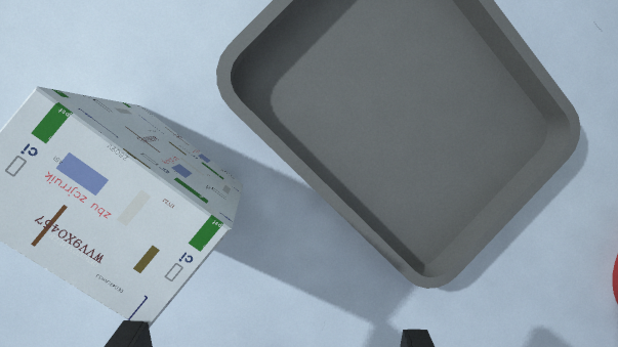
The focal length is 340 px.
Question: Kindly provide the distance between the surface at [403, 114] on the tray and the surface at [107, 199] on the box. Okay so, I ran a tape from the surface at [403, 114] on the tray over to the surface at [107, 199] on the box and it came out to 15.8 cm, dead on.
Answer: 15.8 cm

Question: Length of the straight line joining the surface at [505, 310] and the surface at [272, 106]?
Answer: about 20.9 cm

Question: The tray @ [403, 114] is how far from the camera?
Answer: about 20 cm

